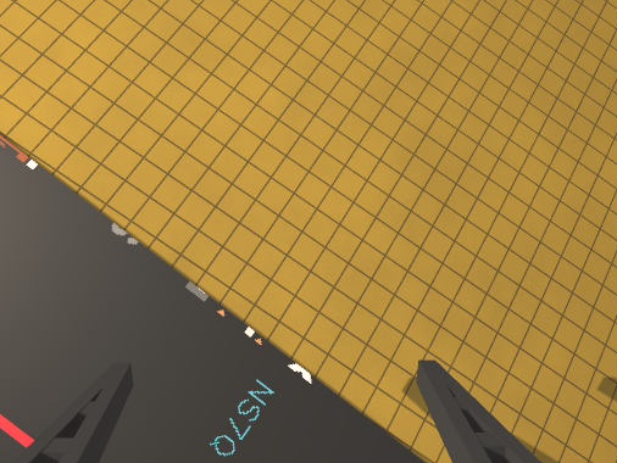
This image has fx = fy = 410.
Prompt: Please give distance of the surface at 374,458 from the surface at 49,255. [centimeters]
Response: ~16.1 cm

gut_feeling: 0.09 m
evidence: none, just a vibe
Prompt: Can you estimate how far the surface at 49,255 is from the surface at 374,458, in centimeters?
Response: ~16.1 cm

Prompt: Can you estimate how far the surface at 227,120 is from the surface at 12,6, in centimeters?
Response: ~11 cm

